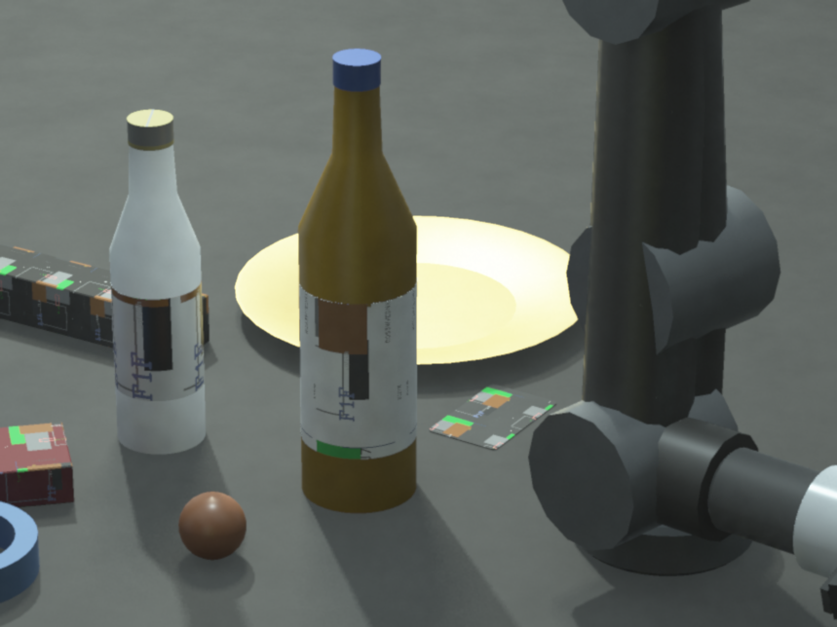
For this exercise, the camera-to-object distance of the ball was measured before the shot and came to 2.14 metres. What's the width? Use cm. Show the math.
Distance ≈ 214.0 cm (given)
Edges: (188, 549), (236, 502)
Apparent span = √((236 - 188)² + (549 - 502)²) = 67 px
Focal length ≈ 3050 px
Real span = distance · apparent span / focal length = 214.0 · 67 / 3050 = 4.7 cm
